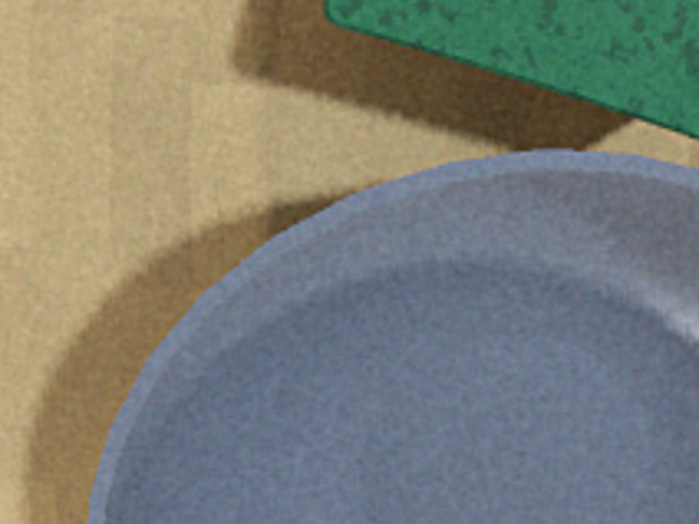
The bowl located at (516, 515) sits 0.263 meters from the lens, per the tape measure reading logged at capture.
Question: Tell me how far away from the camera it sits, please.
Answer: The depth is 0.263 meters.

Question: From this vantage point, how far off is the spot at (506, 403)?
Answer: The depth is 0.253 meters.

